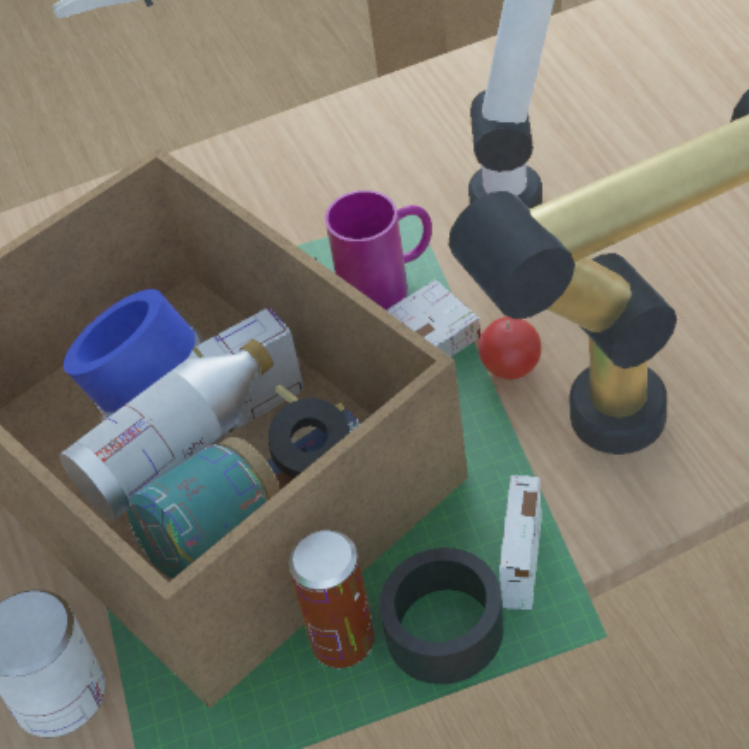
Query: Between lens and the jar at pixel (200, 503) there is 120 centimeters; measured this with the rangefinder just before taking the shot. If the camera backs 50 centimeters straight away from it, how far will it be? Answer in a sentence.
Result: That comes to 170 centimeters.
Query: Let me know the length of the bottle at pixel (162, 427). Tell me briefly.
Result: 18.8 centimeters end to end.
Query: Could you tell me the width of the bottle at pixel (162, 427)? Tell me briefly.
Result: 6.5 centimeters wide.
